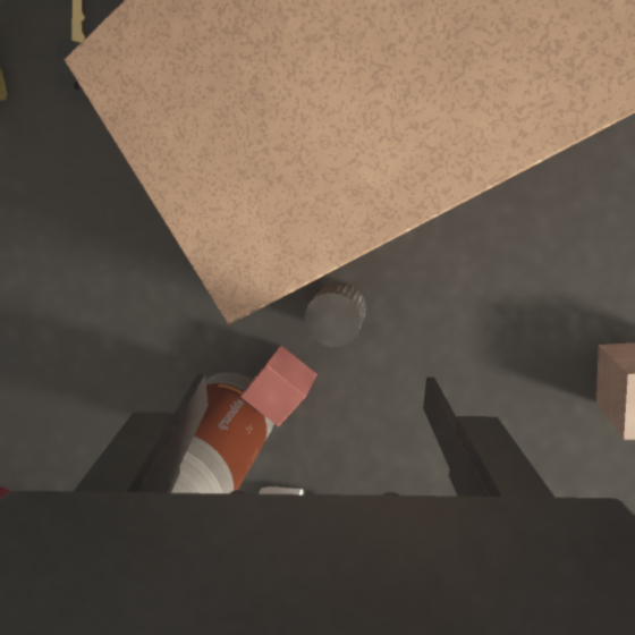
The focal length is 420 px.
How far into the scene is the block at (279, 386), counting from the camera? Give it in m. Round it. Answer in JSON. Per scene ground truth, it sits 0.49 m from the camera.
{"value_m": 0.49}
